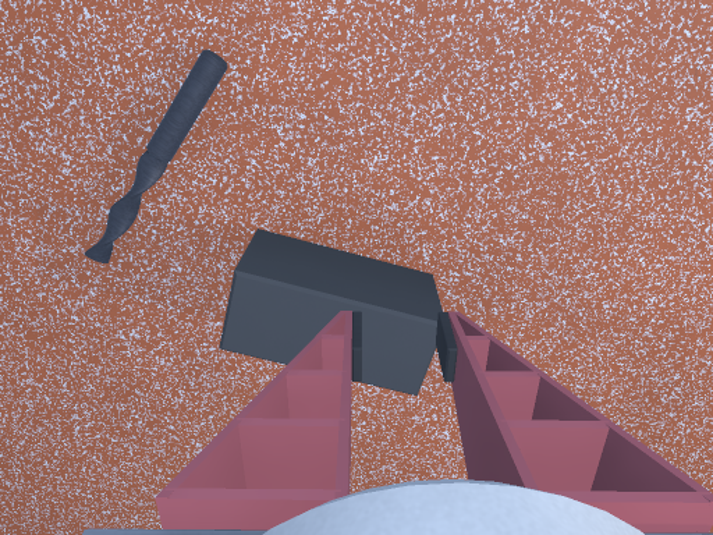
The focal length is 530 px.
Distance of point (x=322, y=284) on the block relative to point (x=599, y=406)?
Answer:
16 cm.
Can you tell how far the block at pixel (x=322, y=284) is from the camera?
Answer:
19.3 cm.
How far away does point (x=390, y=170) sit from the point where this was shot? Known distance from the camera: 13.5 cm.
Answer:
13.5 cm.
